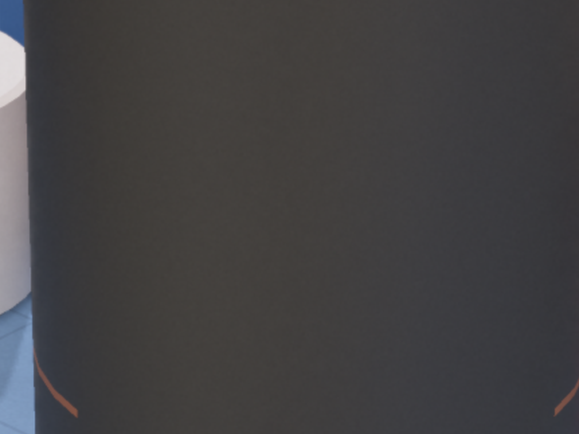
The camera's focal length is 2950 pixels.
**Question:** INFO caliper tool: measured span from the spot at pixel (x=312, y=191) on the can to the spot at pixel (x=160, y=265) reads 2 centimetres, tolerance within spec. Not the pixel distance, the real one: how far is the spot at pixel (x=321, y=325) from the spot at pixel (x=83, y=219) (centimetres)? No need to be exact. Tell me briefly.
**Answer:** I get 3 centimetres.

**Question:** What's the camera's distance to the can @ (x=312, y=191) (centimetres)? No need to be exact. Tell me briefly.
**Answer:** Depth: 31 centimetres.

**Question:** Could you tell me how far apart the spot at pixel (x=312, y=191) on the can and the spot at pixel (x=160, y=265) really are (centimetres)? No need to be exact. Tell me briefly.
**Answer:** The answer is 2 centimetres.

